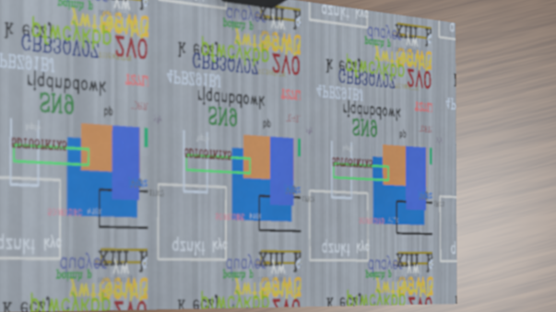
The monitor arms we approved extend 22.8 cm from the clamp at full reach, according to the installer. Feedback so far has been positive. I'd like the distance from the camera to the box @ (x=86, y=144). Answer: 56 cm.
